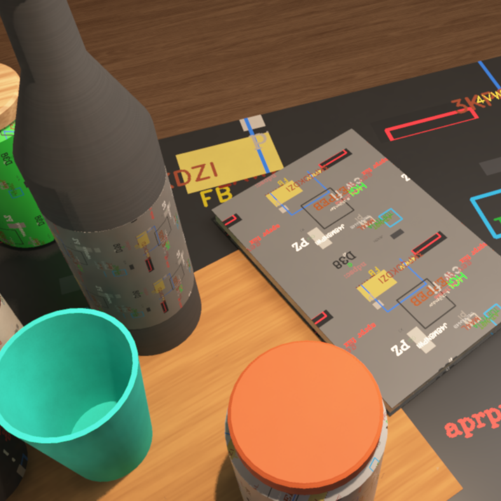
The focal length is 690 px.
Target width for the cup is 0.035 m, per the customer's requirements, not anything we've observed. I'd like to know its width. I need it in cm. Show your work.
Depth: about 42.2 cm
Opposite edges: (7, 342), (152, 429)
Size in pixels = sqrt((152 - 7)^2 + (429 - 342)^2) = 169 px
Actual size = depth * size in pixels / focal length = 42.2 * 169 / 690 = 10.3 cm
